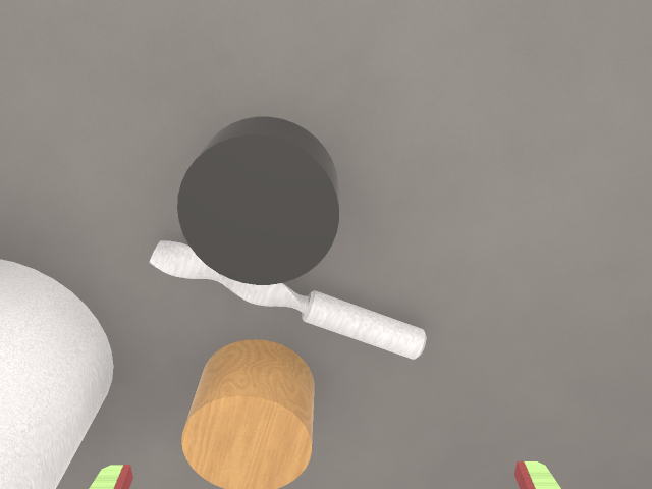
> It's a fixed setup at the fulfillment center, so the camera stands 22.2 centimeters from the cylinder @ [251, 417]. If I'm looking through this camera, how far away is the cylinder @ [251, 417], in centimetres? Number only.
22.2
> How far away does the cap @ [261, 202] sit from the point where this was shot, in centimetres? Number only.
19.3
